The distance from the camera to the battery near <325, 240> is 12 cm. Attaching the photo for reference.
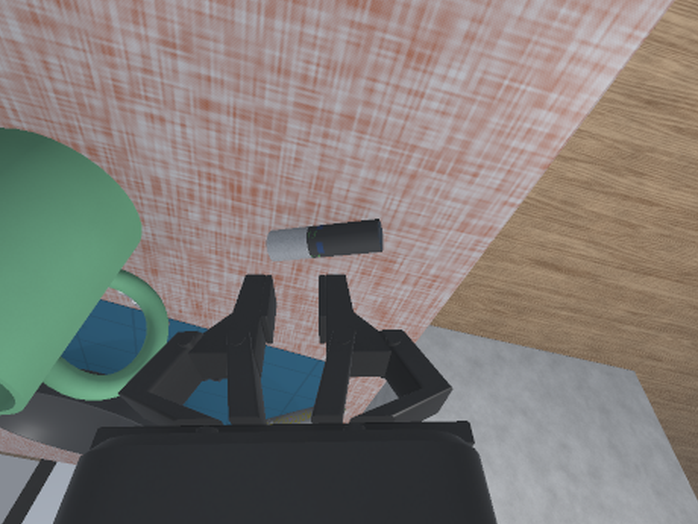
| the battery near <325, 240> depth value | 12 cm |
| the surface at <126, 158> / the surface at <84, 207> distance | 2 cm |
